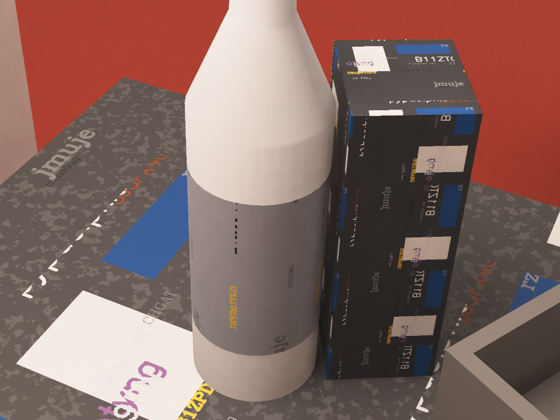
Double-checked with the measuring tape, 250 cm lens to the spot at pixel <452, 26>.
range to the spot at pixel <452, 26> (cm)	250
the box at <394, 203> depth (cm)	46.7
